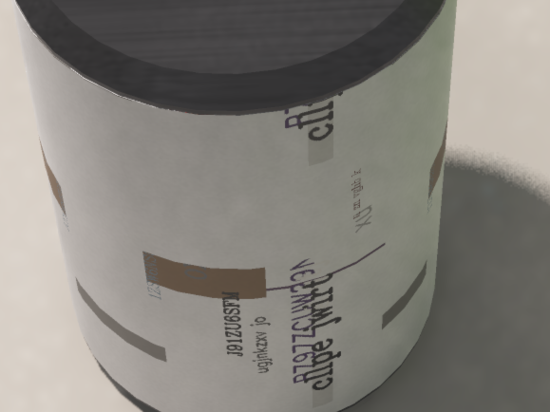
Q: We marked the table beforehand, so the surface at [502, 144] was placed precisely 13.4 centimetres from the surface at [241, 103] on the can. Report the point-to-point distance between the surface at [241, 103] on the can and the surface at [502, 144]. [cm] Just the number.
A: 13.4
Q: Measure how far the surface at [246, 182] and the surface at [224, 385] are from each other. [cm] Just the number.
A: 6.4
